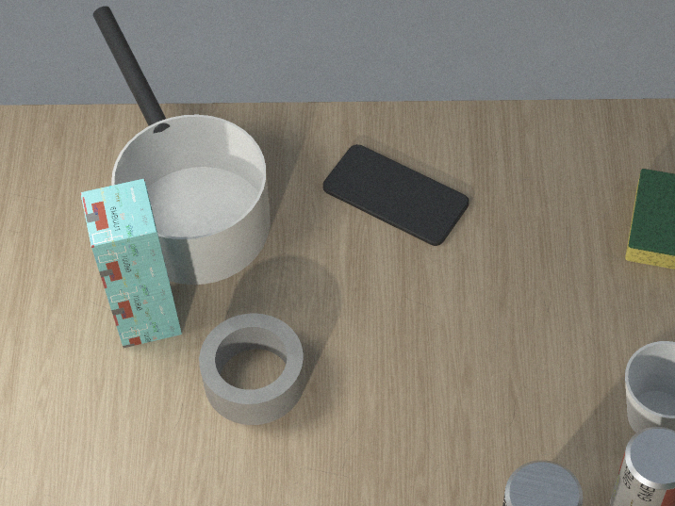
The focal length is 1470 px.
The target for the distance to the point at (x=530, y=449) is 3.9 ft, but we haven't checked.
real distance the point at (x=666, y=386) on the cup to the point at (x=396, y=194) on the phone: 1.3 ft
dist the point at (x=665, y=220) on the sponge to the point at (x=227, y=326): 1.7 ft
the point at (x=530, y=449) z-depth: 5 ft
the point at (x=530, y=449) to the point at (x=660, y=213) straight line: 1.1 ft
